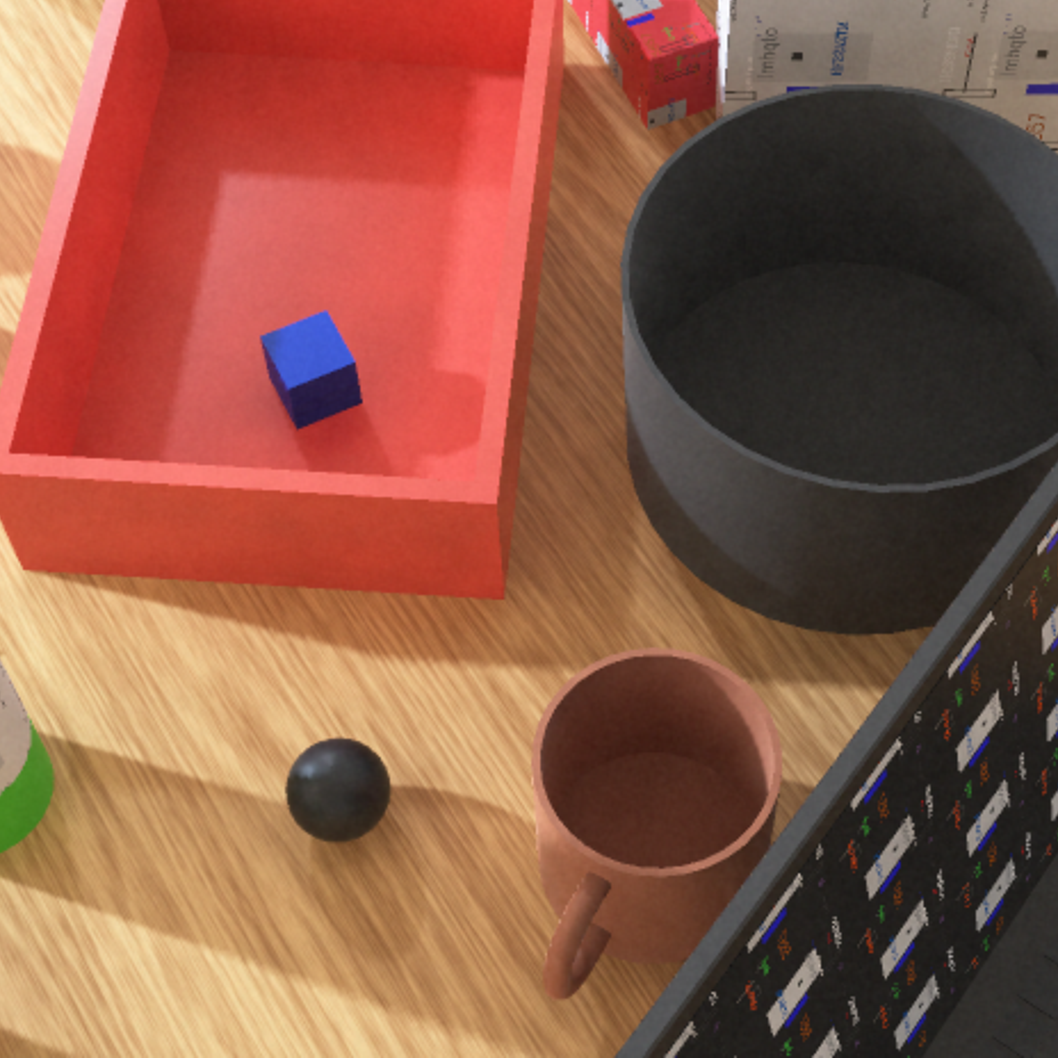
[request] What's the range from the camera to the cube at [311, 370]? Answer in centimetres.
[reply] 91.4 cm
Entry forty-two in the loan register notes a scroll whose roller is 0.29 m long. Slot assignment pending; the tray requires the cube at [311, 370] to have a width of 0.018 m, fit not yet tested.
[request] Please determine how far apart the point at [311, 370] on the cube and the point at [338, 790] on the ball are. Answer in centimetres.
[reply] 19.6 cm
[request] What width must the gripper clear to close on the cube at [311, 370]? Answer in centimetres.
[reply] 3.3 cm
